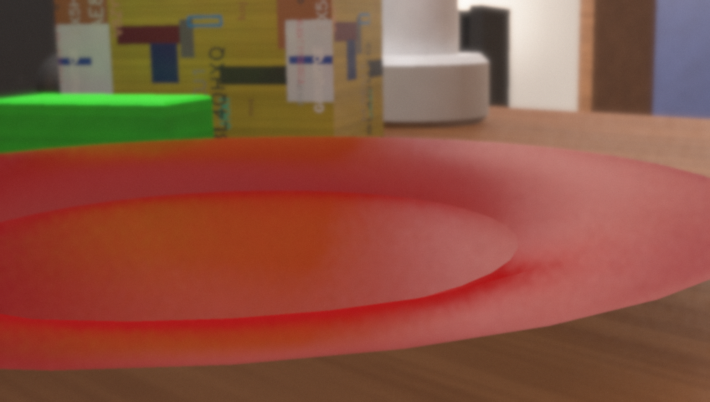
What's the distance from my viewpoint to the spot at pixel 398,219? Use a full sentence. The depth at the spot at pixel 398,219 is 0.234 metres.
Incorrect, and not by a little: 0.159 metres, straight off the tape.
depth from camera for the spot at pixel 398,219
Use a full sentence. In camera coordinates, the spot at pixel 398,219 has a depth of 0.159 metres.
